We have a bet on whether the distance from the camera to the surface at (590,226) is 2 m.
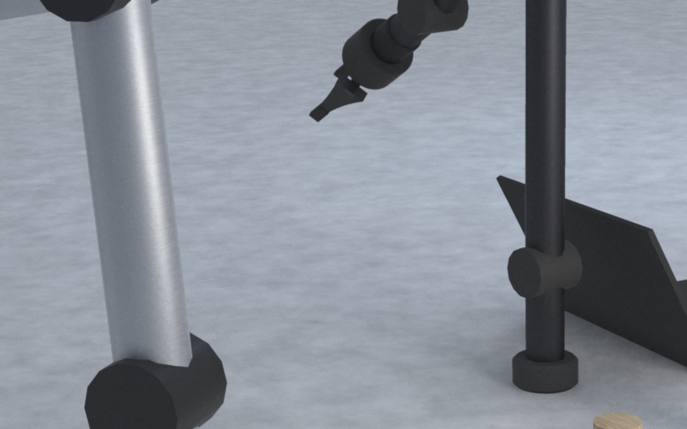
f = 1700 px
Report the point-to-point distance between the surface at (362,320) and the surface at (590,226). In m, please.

0.39 m

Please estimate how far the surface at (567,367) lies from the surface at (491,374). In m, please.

0.12 m

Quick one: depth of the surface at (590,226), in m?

2.13 m

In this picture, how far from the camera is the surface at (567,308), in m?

2.37 m

